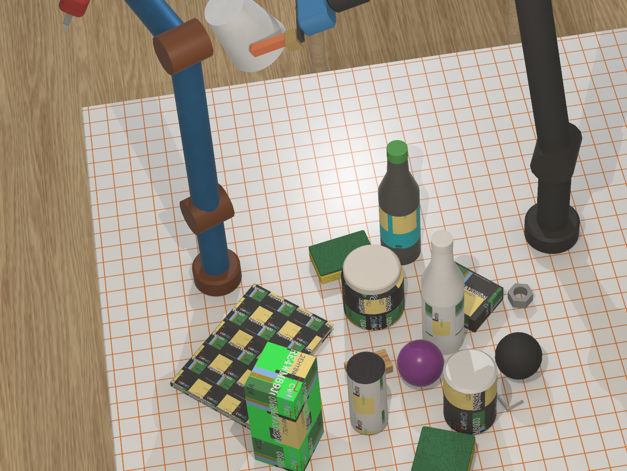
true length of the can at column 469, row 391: 0.12 m
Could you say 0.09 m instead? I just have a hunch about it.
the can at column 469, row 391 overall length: 0.12 m
